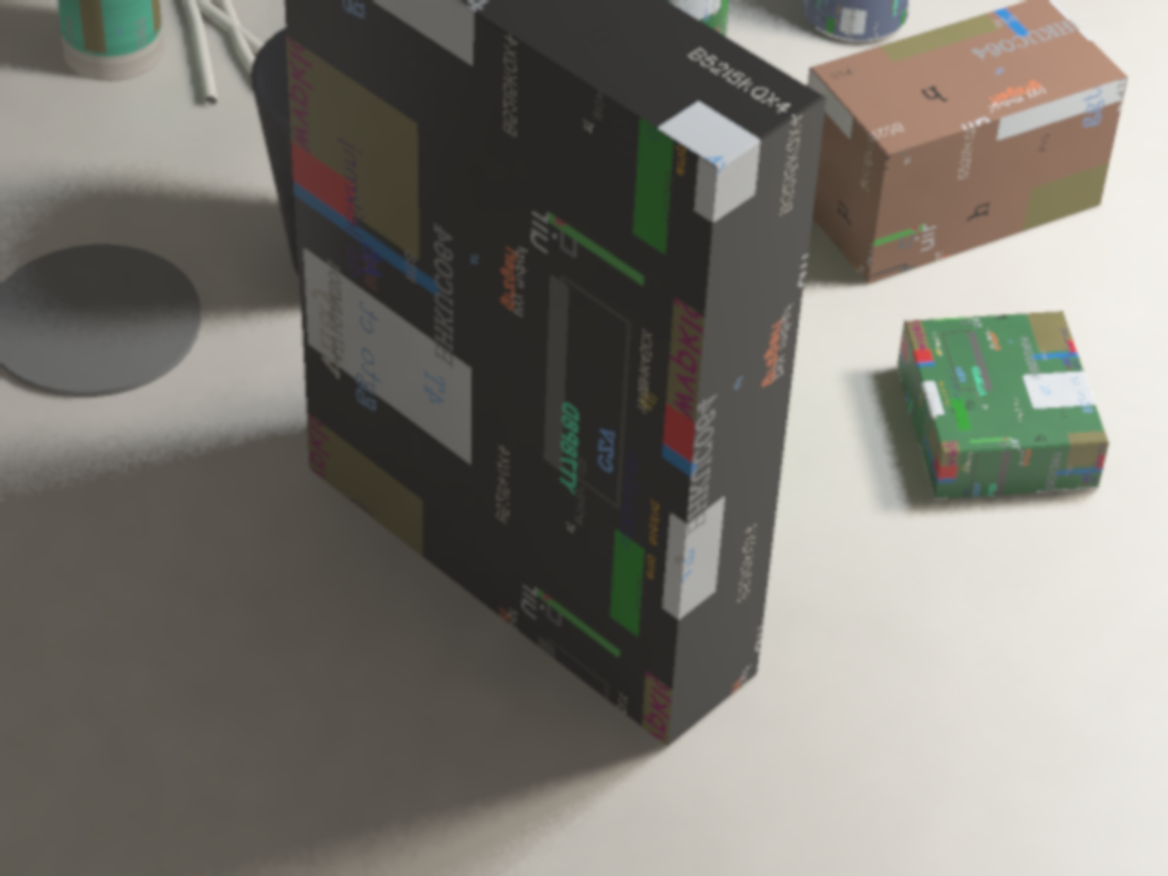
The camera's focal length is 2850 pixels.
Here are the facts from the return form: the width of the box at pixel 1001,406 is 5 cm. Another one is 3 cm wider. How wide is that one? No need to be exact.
8 cm
